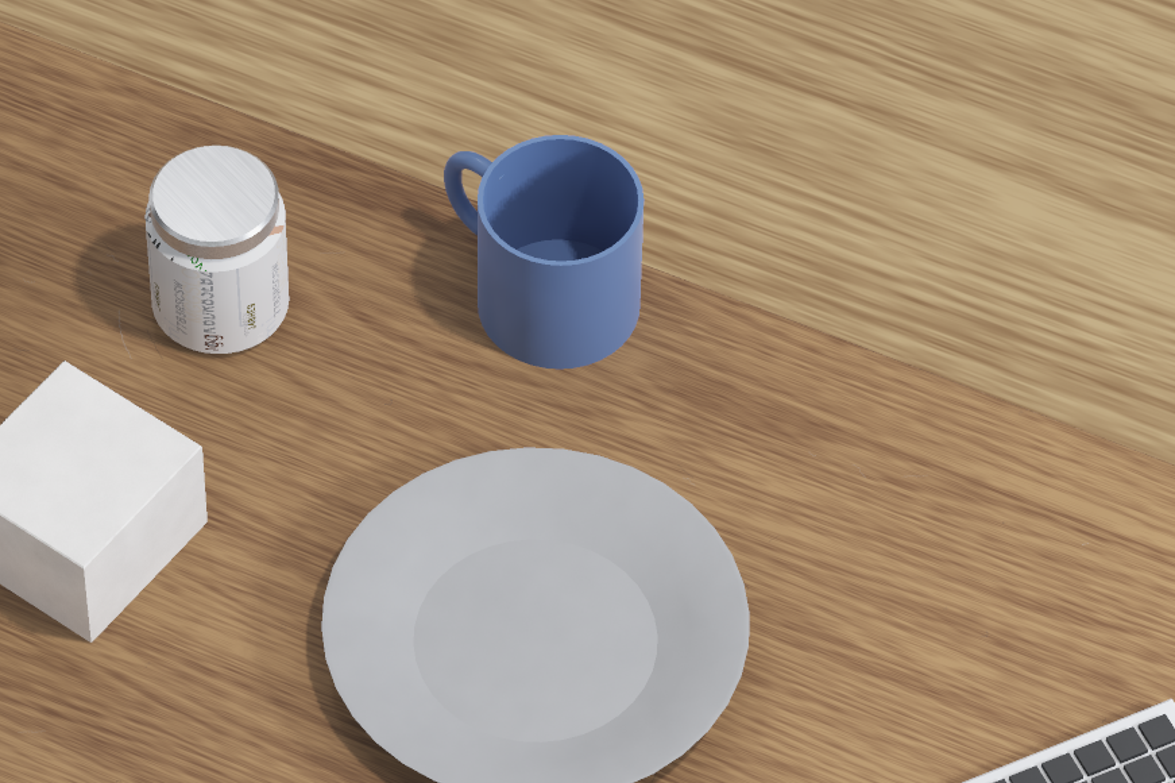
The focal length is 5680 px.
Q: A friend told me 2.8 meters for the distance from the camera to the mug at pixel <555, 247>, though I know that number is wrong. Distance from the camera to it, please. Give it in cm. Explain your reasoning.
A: Real span ≈ 9.3 cm
Opposite edges: (477, 267), (642, 236)
Apparent span = sqrt((642 - 477)^2 + (267 - 236)^2) = 168 px
Depth = focal length * real span / apparent span = 5680 * 9.3 / 168 = 314.4 cm
